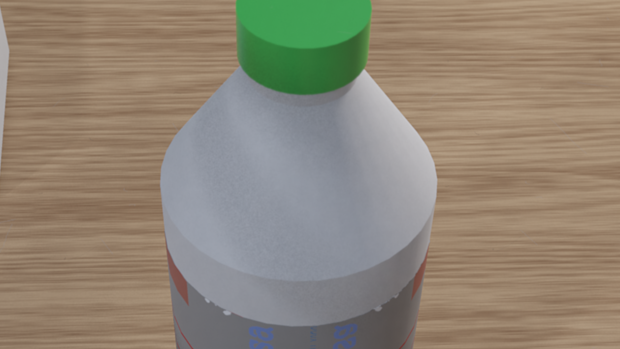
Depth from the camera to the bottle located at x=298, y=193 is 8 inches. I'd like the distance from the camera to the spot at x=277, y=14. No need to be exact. 8 inches
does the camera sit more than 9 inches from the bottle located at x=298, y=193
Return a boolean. false
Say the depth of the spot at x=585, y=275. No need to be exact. 13 inches
